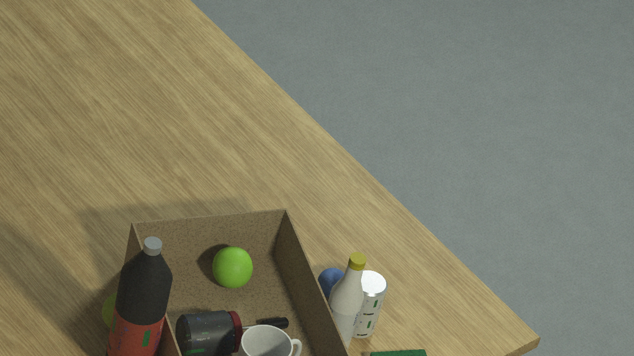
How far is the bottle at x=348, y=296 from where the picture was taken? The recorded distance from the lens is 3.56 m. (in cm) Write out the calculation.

Distance from the camera ≈ 356.0 cm (given)
There's nothing to calculate: the depth is 356.0 cm.
